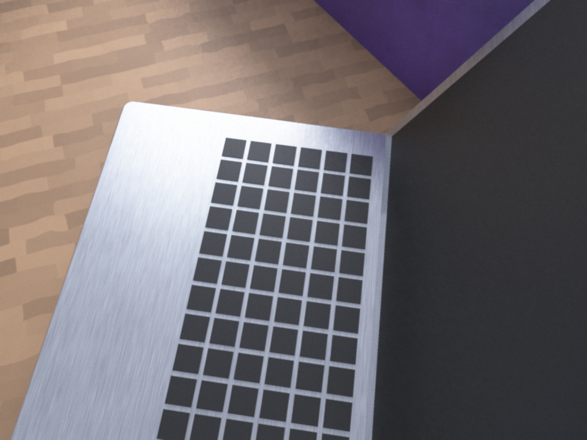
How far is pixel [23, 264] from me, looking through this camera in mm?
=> Roughly 311 millimeters.
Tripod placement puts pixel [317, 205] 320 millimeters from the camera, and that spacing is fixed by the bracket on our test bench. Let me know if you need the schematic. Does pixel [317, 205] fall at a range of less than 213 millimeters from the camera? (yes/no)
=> No.
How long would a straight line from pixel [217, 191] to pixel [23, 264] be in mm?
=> Roughly 143 millimeters.
